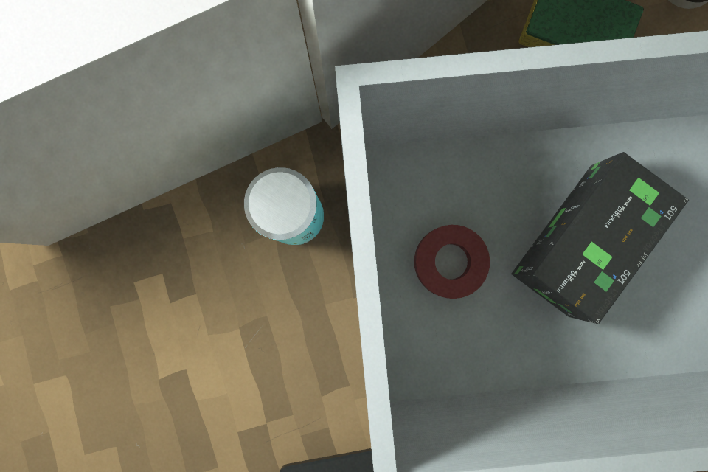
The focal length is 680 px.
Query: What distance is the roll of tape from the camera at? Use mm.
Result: 600
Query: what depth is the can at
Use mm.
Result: 489
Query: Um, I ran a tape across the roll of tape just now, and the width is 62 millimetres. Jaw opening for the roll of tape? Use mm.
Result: 62
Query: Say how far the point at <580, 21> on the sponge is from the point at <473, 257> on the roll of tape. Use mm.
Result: 215
